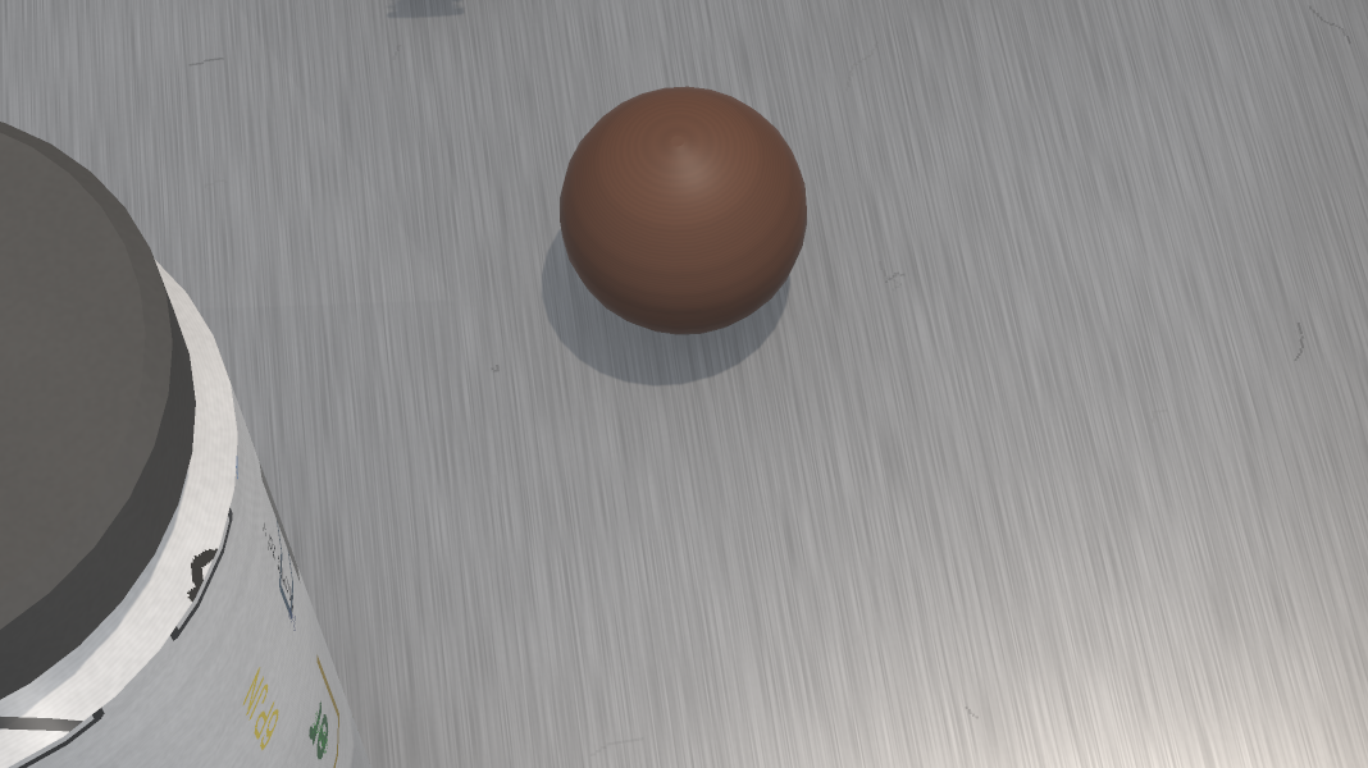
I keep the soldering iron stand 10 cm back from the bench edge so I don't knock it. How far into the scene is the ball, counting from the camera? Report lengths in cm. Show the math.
True size ≈ 3.4 cm
Edge pixels: (560, 211), (806, 211)
Size in the image = 806 - 560 = 246 px
Focal length ≈ 2920 px
Depth = focal length × true size / size in the image = 2920 × 3.4 / 246 = 40.4 cm
